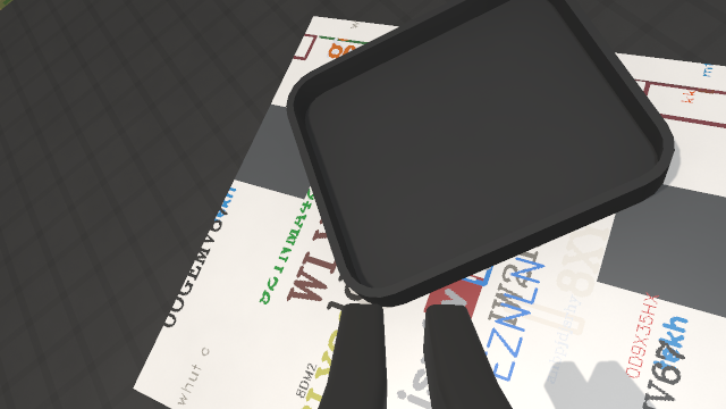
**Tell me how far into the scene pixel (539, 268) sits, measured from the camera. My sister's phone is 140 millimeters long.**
The depth at pixel (539, 268) is 283 millimeters.

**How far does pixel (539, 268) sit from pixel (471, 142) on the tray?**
The Euclidean distance from pixel (471, 142) on the tray to pixel (539, 268) measures 79 millimeters.

